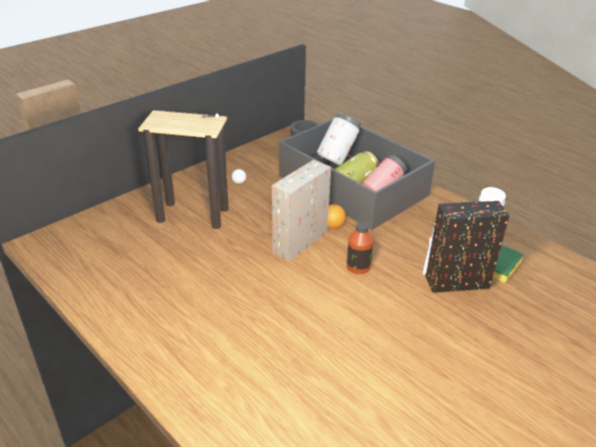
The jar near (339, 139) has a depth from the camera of 1.73 m.
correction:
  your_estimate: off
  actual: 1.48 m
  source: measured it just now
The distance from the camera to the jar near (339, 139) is 1.48 m.
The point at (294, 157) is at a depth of 1.53 m.
